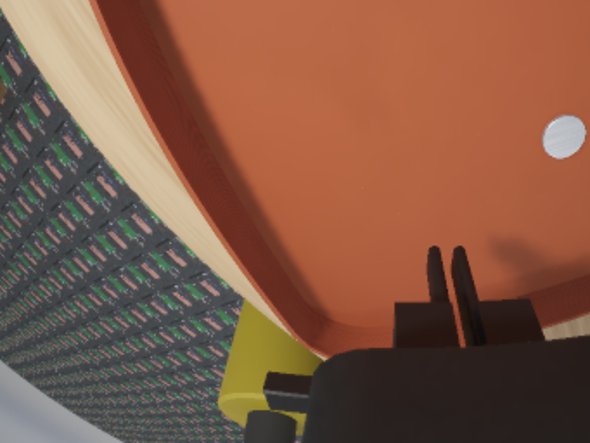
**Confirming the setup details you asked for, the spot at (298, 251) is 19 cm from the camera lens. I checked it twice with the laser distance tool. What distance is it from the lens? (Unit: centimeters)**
19 cm

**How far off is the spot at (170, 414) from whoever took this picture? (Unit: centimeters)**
254.5 cm

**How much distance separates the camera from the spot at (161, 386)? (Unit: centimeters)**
217.9 cm

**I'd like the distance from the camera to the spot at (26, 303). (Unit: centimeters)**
192.4 cm

